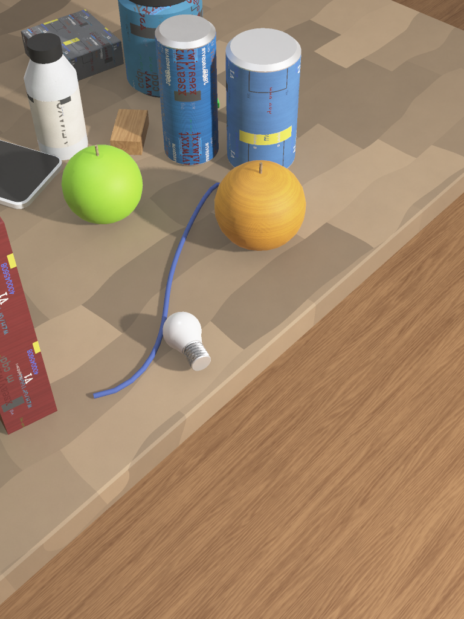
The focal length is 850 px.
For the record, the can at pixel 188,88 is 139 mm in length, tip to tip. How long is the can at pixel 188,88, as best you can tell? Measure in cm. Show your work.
Physical size ~ 13.9 cm (from the question)
Answer: 13.9 cm
